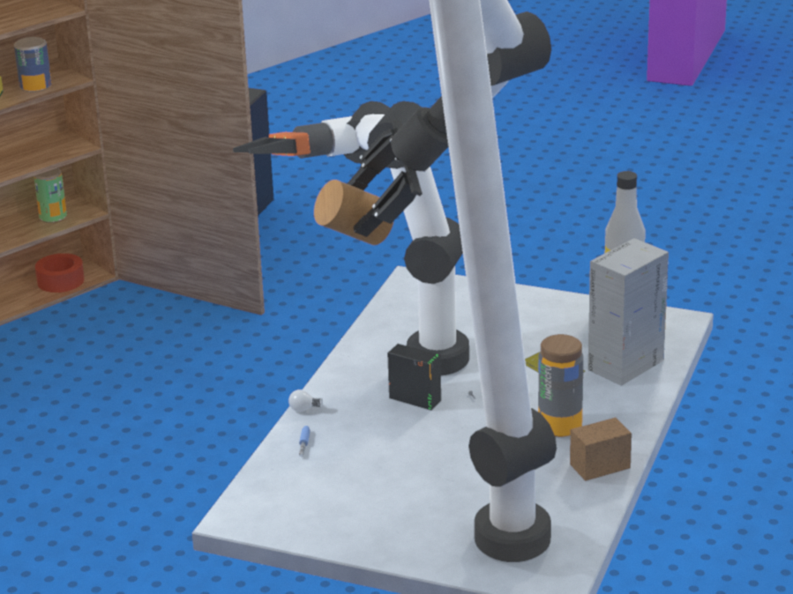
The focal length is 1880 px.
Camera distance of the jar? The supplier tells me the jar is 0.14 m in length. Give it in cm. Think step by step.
Physical size = 14.0 cm (your figure)
Edge pixels: (561, 334), (561, 436)
Size in the image = 436 - 334 = 102 px
Distance = focal length · physical size / size in the image = 1880 · 14.0 / 102 = 258.0 cm
